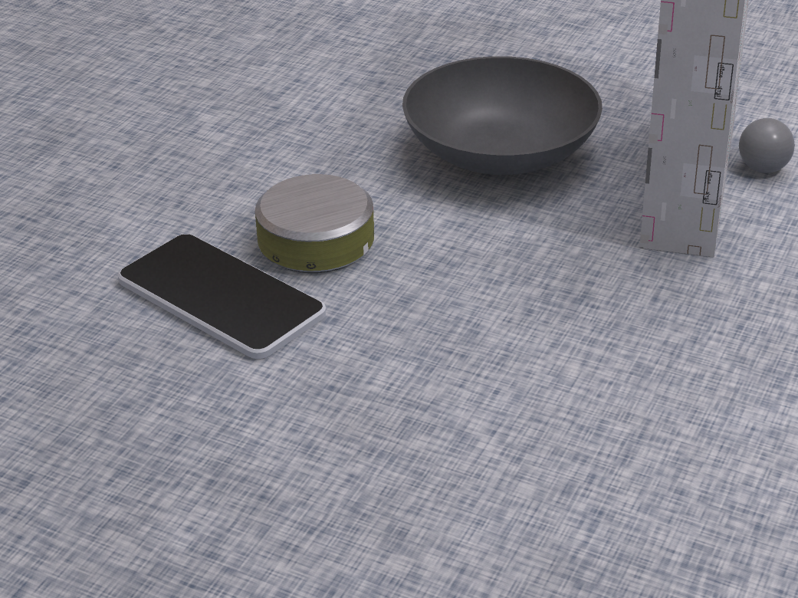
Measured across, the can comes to 8 cm.
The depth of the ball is 119 cm.
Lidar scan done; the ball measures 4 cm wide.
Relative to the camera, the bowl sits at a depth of 123 cm.
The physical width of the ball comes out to 4 cm.
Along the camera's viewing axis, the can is 105 cm out.
